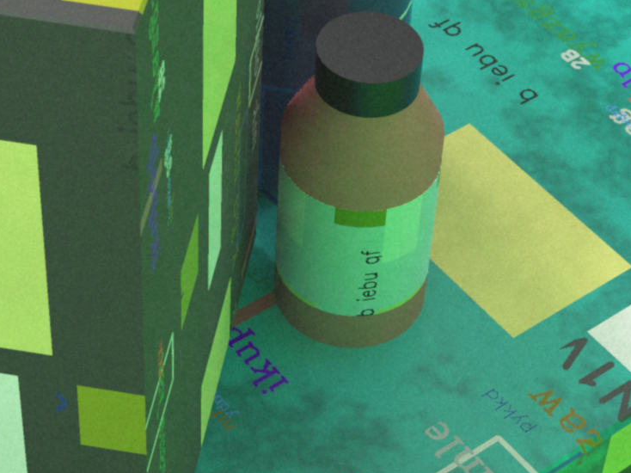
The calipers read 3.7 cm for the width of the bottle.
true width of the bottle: 3.7 cm
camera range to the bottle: 44.7 cm
